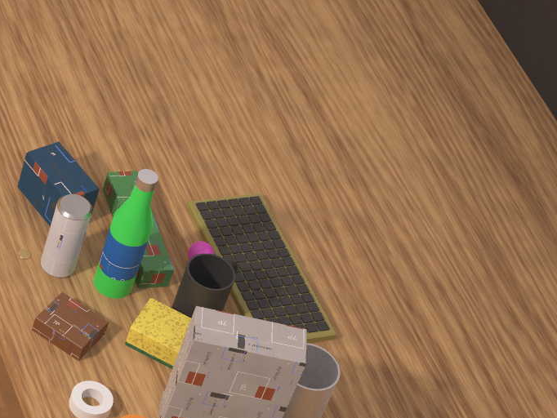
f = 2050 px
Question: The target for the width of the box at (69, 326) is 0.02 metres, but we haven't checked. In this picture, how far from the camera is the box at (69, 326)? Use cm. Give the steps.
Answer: Actual span ≈ 9.2 cm
Edges: (44, 308), (96, 343)
Span in pixels = sqrt((96 - 44)^2 + (343 - 308)^2) = 63 px
Distance from the camera = focal length * actual span / span in pixels = 2050 * 9.2 / 63 = 299.4 cm
